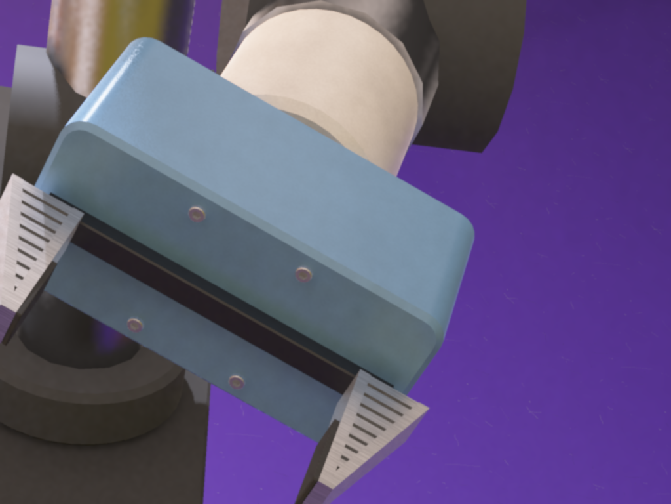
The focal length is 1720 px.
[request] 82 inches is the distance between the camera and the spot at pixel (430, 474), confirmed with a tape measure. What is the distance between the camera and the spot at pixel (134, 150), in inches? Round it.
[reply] 18
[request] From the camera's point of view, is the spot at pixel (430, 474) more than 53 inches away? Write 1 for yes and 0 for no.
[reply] 1
